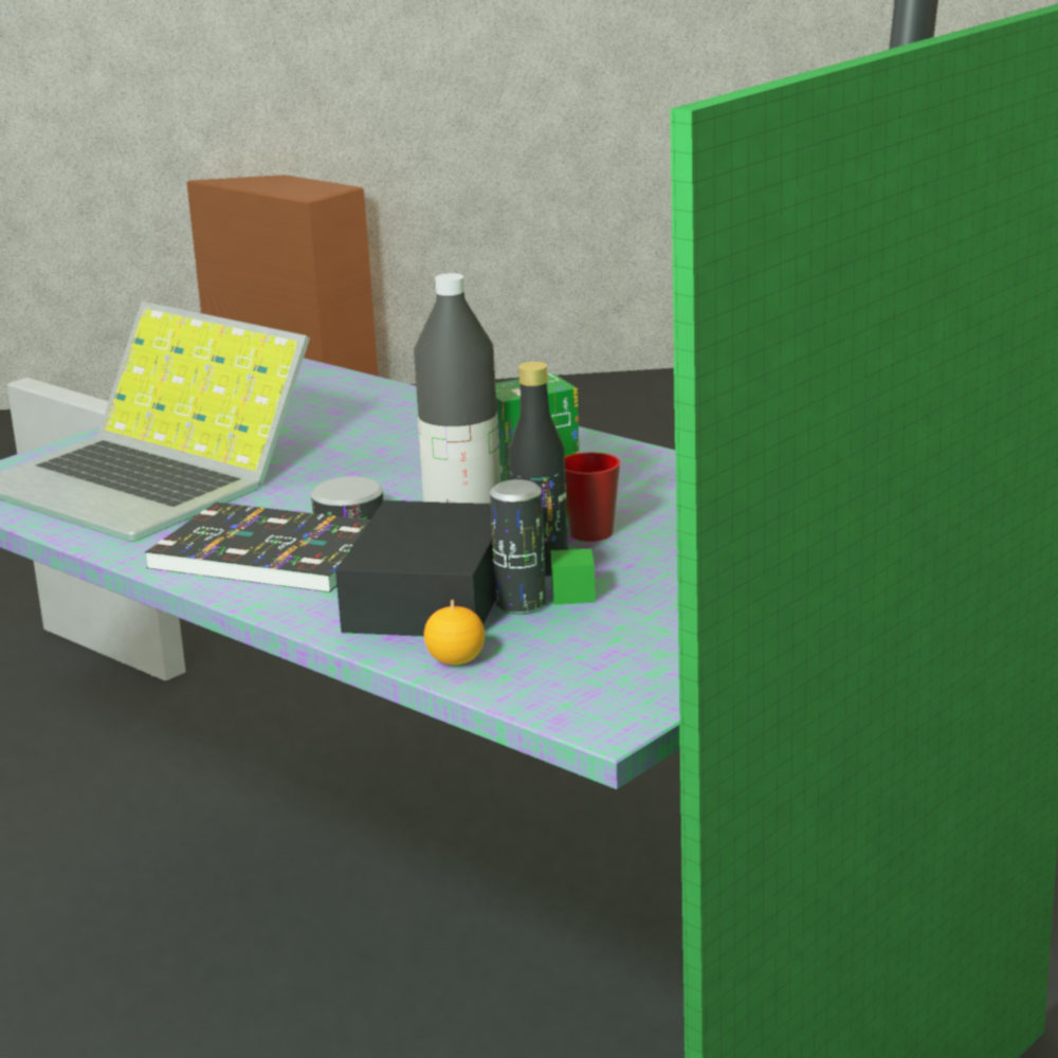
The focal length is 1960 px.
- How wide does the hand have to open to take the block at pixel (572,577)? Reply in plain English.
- That'd be about 0.04 m.
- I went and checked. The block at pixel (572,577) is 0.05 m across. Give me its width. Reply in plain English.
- 0.05 m
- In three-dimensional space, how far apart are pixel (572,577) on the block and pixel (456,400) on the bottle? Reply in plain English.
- 0.27 m
